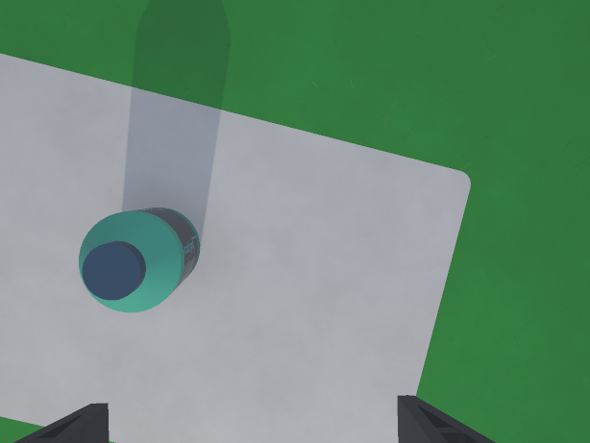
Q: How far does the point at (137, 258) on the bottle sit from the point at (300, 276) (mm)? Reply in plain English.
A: Around 159mm, point to point.
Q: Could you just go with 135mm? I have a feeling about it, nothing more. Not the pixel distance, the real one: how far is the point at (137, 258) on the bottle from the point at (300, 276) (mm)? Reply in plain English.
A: About 159mm.
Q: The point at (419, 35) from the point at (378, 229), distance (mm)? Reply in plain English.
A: My estimate is 147mm.
